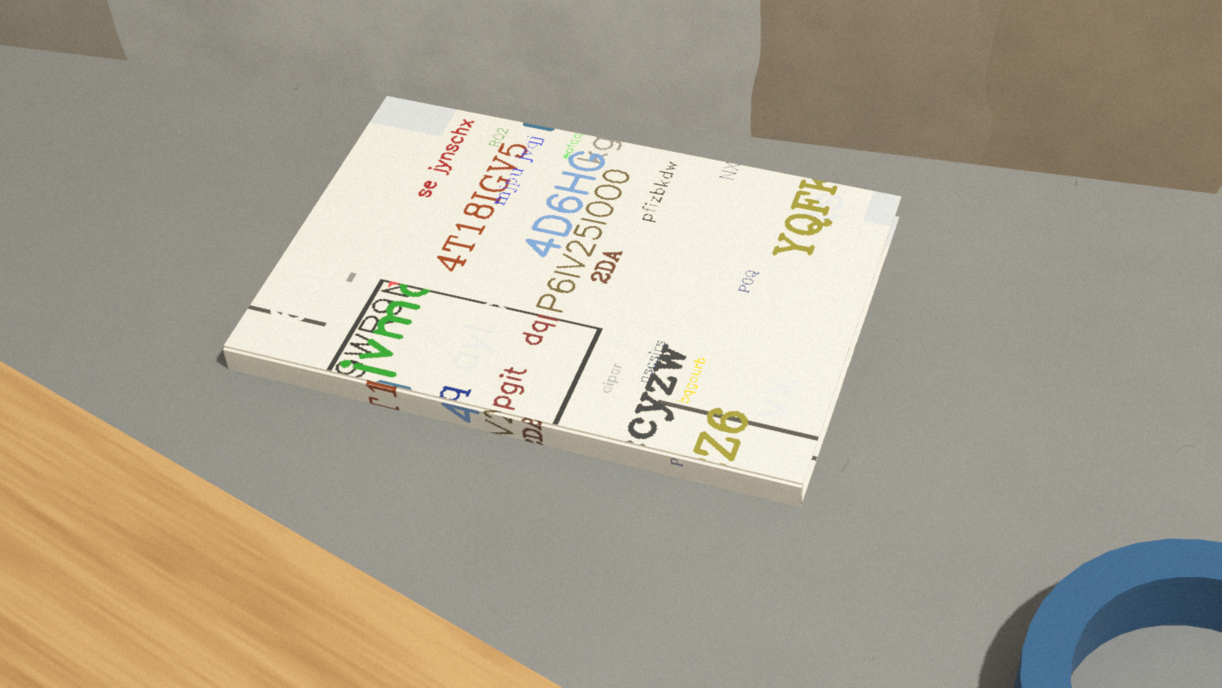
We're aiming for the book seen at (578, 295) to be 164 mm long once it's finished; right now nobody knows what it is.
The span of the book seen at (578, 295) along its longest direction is 200 mm.
